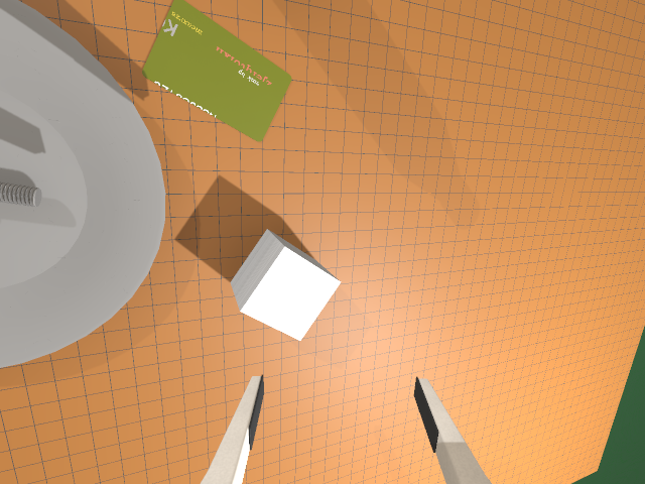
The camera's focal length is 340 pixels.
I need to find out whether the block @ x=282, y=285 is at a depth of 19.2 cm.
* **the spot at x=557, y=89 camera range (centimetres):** 34.9
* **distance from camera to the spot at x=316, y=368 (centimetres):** 32.7
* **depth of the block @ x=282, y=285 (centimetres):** 23.2
